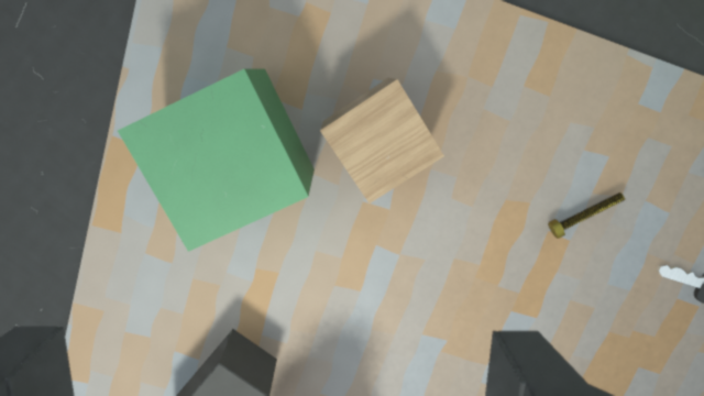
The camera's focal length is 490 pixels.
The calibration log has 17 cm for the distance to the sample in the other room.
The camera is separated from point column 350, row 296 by 26 cm.
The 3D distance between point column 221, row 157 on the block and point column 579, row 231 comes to 18 cm.
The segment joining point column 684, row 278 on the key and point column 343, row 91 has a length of 20 cm.
